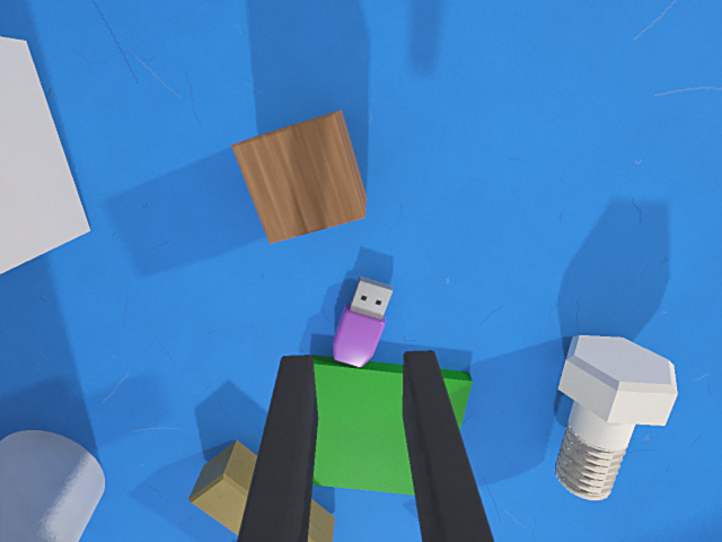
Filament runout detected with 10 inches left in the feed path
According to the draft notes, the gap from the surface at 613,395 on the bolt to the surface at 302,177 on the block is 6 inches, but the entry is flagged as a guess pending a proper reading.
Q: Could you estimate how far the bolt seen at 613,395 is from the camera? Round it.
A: Roughly 5 inches.
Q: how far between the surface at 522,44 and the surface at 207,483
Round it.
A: Roughly 7 inches.
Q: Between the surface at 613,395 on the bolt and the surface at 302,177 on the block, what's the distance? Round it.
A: Roughly 4 inches.
